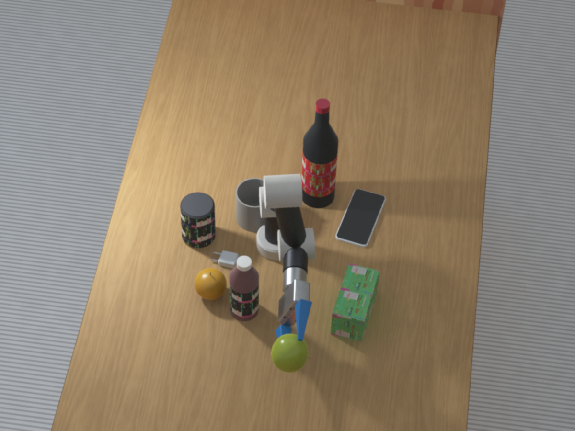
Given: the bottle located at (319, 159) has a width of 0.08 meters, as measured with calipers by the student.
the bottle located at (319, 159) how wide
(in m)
0.08 meters

